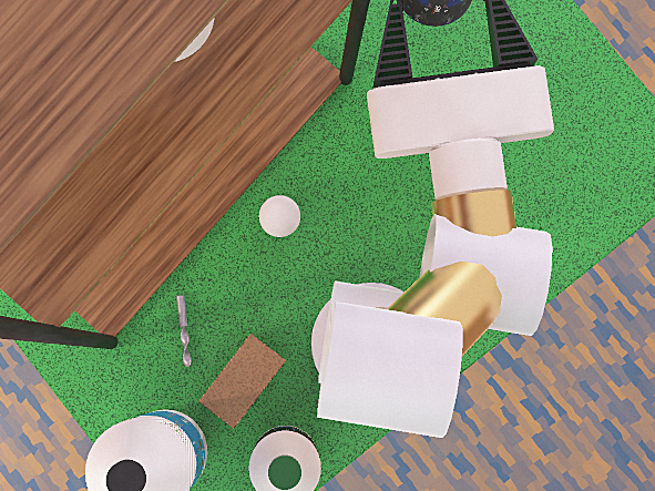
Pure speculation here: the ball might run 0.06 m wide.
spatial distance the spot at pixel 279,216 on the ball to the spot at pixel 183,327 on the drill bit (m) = 0.15
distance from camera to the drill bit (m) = 1.27
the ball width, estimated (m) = 0.04
